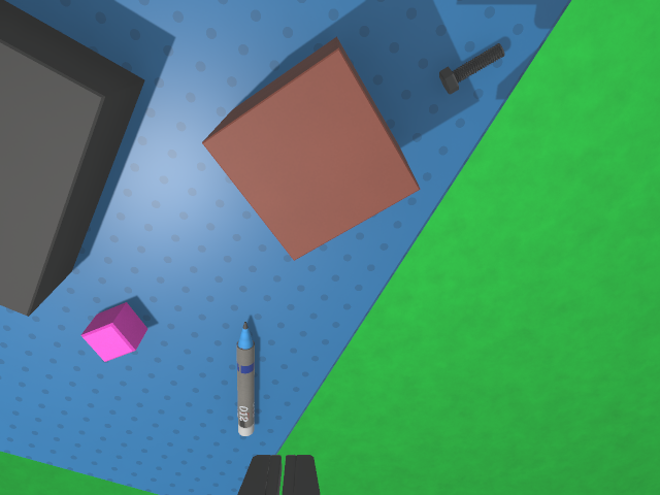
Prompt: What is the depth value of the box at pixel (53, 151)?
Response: The depth is 6.6in.

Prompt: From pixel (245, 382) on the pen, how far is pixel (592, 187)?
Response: Around 43.1in.

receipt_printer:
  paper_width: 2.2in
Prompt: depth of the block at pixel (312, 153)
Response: Approximately 6in.

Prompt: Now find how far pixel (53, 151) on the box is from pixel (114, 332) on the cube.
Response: Approximately 4.1in.

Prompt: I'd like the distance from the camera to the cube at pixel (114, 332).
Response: The depth is 9.2in.

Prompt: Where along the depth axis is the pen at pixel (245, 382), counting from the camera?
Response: Roughly 10.4in.

